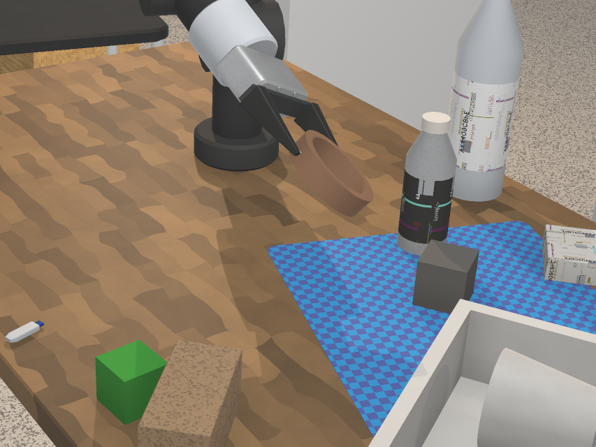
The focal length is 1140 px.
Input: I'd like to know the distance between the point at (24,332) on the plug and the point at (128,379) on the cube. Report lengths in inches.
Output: 7 in
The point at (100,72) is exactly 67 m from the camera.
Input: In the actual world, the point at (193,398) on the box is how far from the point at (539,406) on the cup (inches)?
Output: 11 in
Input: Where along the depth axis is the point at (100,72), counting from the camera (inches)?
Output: I think there's been a mix-up: it looks like 67 in, not 67 m.
